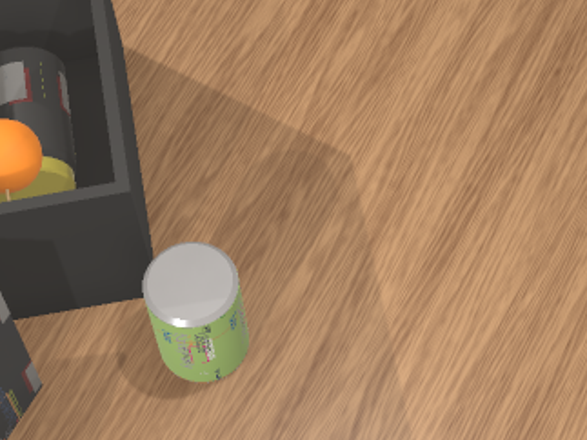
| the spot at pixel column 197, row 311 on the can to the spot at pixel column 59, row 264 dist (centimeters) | 13 |
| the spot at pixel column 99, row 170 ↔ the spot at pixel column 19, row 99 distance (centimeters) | 10 |
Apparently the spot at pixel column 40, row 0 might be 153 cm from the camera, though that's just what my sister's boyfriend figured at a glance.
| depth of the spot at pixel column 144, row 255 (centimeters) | 135 |
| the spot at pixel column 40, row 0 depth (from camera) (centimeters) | 145 |
